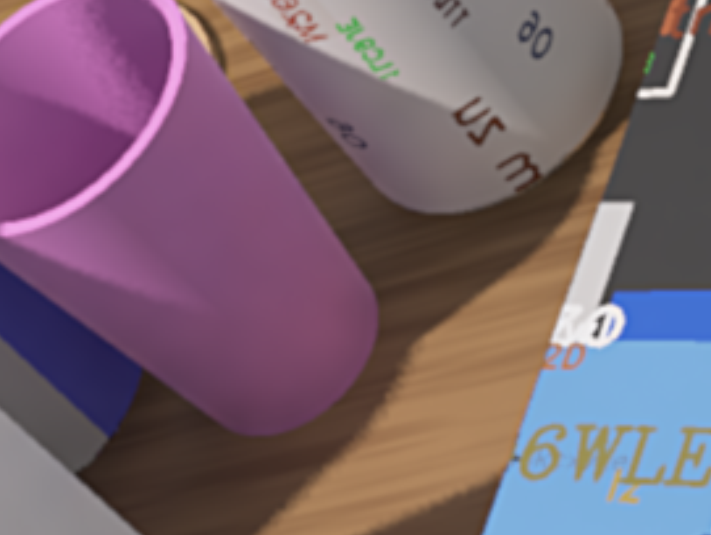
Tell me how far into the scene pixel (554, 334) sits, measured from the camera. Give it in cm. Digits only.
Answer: 67.8
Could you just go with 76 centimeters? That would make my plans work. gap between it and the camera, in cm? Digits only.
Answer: 67.8
